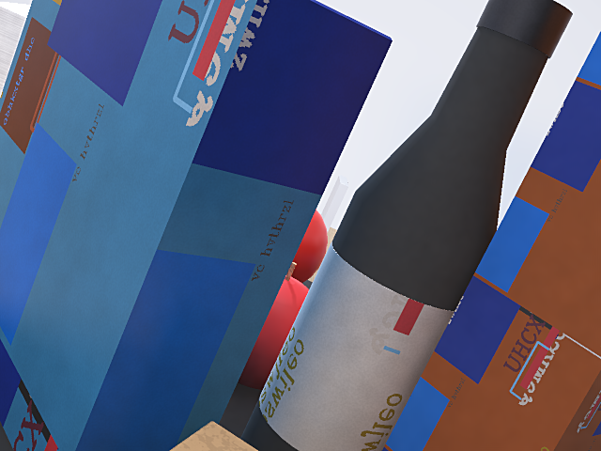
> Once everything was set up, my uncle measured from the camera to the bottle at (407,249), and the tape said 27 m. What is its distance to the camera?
27 m can't be right. It looks like about 27.1 centimeters.
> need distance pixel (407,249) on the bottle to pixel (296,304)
Somewhere around 13.2 centimeters.
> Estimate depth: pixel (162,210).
Around 23.4 centimeters.
